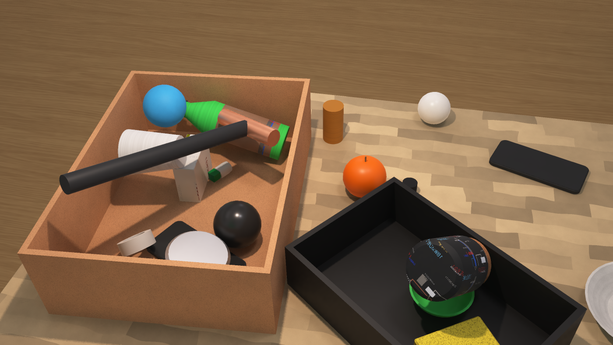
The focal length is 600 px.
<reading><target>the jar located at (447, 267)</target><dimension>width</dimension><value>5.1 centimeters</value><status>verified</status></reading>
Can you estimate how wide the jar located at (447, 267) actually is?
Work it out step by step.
True size = 5.1 cm (your figure)
No estimate is needed, so the answer is 5.1 cm.
